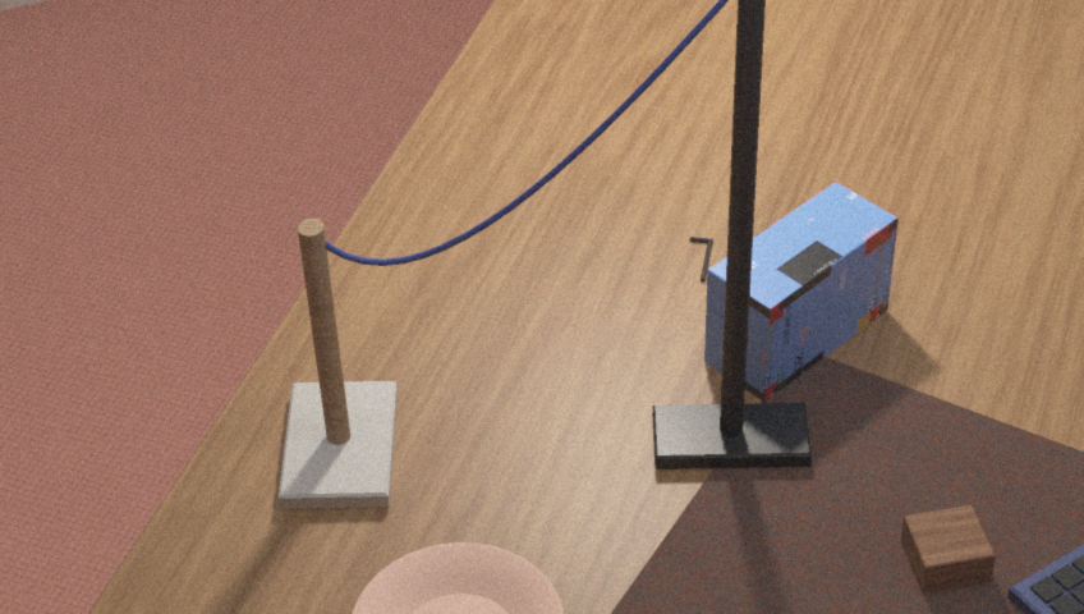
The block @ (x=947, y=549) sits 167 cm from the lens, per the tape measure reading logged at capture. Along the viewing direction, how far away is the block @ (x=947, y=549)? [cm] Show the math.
Depth = 167.0 cm, as given
So the depth is 167.0 cm.
